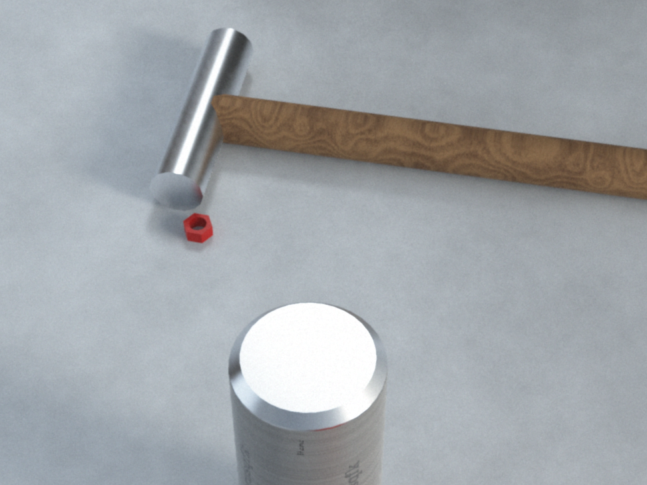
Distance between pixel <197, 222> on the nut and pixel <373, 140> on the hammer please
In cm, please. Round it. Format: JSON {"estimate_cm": 10}
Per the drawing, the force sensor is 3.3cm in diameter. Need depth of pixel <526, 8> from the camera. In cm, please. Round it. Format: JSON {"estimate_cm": 79}
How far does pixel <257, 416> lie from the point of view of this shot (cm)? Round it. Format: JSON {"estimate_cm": 45}
